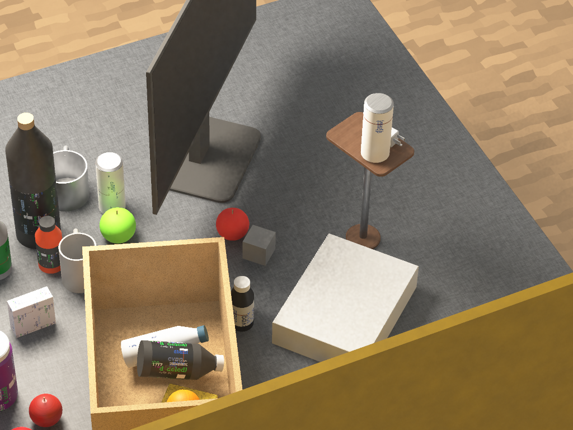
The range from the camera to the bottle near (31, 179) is 3.5 m.
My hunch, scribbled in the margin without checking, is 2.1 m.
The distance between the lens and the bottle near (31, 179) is 3.5 m.
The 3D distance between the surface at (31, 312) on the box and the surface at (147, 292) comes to 0.2 m.
